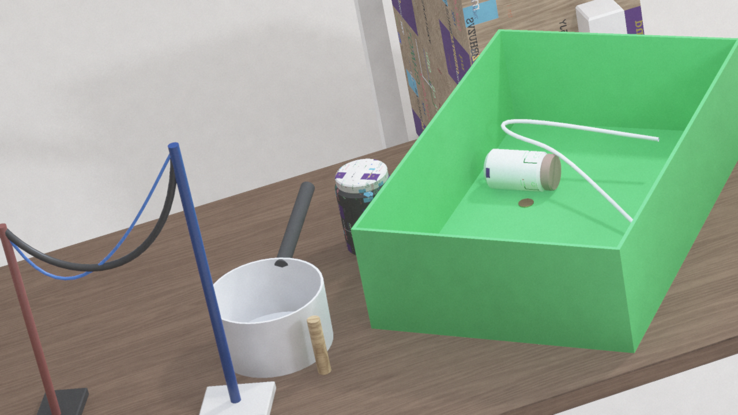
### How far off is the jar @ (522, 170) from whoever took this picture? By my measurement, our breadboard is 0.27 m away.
approx. 3.76 m

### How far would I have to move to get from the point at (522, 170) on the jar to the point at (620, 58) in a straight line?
approx. 0.25 m

